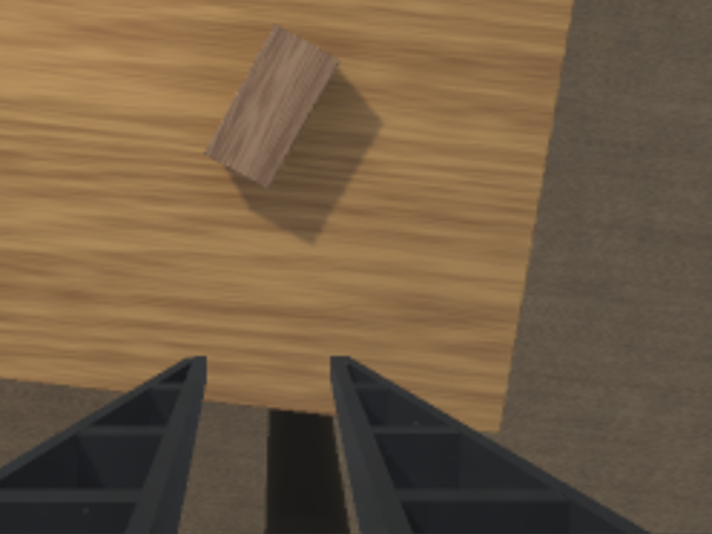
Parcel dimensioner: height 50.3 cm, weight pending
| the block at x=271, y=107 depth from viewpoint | 36.1 cm |
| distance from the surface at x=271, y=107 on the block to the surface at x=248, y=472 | 110.2 cm |
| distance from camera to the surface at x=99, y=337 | 43.4 cm |
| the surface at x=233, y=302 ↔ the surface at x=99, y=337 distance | 9.3 cm |
